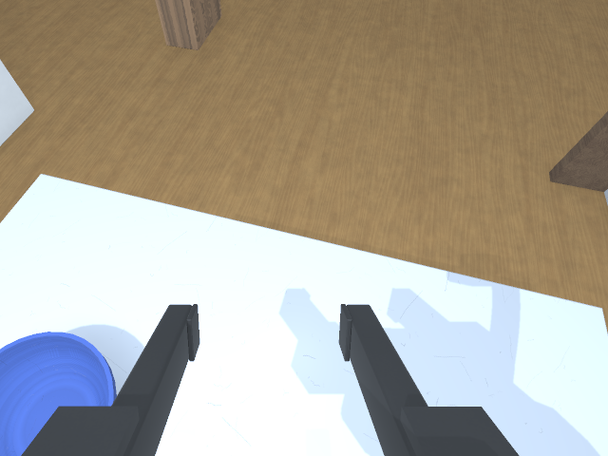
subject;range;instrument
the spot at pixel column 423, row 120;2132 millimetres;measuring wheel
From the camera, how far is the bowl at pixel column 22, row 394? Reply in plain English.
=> It's 308 millimetres away.
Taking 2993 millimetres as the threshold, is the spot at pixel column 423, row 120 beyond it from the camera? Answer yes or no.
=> No
